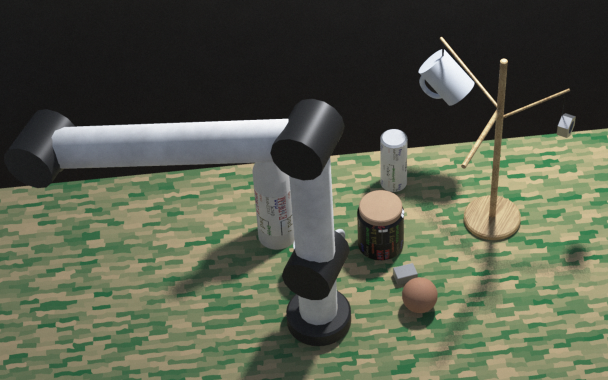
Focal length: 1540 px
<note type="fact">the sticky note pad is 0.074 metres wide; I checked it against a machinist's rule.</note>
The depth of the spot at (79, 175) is 3.64 metres.
